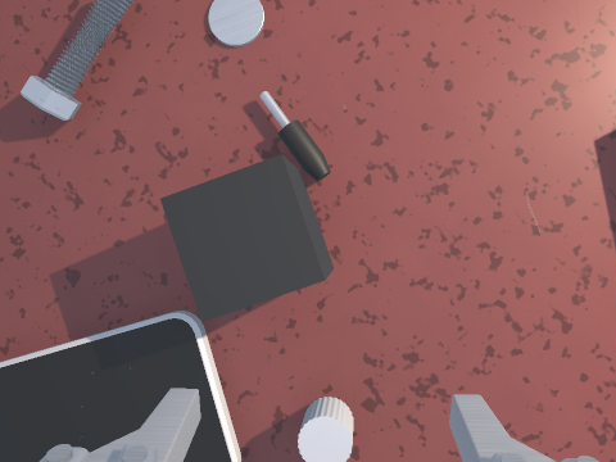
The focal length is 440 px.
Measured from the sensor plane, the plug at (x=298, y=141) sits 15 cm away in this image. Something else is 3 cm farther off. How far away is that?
18 cm

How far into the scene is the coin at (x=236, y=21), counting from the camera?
16 cm

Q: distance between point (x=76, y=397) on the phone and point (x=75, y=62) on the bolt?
11.9 cm

